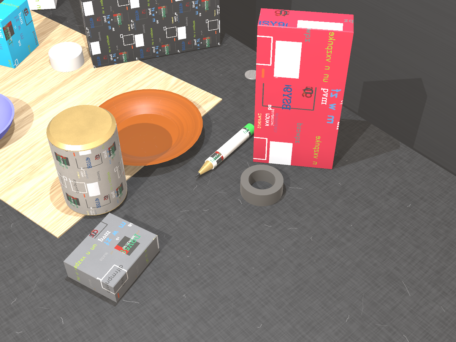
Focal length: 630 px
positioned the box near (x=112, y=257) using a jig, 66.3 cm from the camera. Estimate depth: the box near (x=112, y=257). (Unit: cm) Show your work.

Distance = 66.3 cm (your figure)
Answer: 66.3 cm
